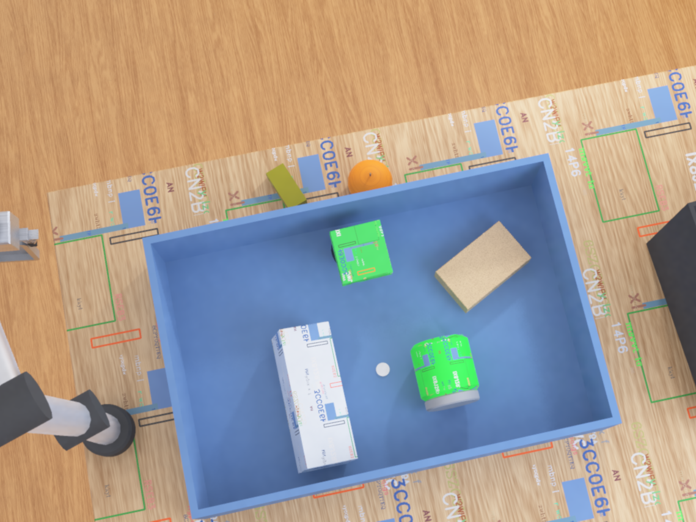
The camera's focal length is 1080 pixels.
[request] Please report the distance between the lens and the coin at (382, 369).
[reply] ~1.62 meters.
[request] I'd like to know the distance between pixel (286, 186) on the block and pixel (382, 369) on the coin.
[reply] ~0.32 meters.
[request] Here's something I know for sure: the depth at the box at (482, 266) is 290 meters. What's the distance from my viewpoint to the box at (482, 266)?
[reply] Roughly 1.62 meters. The 290 meters figure must have the wrong number or unit.
